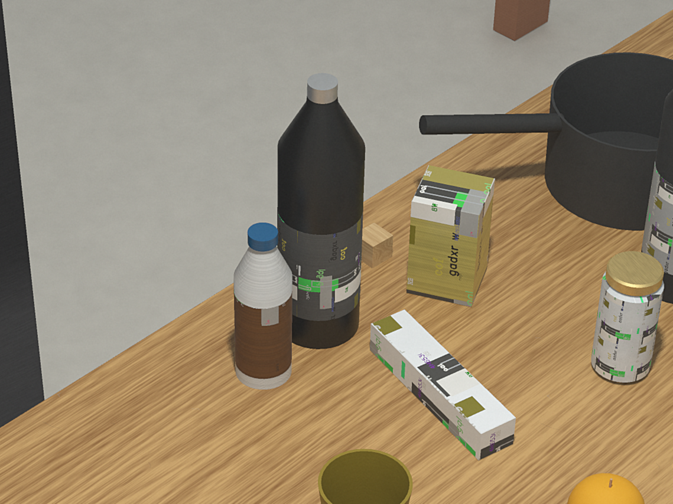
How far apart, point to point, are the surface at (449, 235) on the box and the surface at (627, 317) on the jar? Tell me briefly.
Around 0.22 m.
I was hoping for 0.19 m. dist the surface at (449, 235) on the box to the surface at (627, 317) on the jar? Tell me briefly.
Looks like 0.22 m.
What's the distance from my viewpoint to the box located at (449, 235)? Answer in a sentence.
That's 2.01 m.
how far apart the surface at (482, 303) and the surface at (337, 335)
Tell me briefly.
~0.18 m
